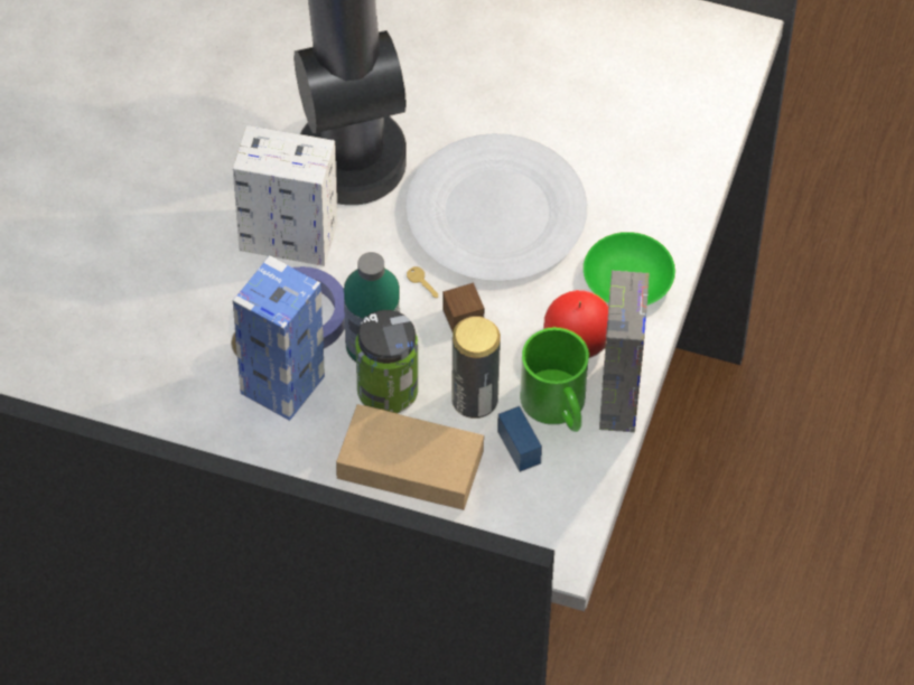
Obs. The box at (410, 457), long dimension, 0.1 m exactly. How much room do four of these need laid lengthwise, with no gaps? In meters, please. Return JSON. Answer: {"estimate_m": 0.4}
